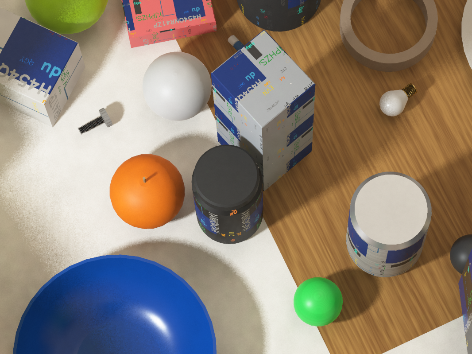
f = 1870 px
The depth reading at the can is 169 cm.
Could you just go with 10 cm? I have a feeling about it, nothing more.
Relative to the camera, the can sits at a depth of 169 cm.
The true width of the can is 7 cm.
